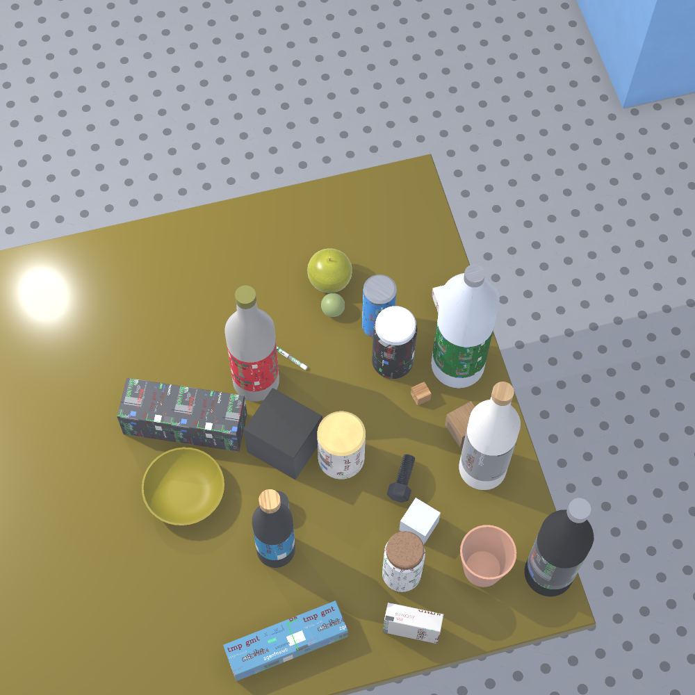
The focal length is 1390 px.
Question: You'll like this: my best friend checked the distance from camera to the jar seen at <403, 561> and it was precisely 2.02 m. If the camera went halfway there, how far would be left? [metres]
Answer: 1.01 m

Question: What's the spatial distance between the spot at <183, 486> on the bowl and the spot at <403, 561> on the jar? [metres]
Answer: ~0.4 m

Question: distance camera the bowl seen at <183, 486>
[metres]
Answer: ~2.2 m

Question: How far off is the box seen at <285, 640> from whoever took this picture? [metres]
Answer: ~2.06 m

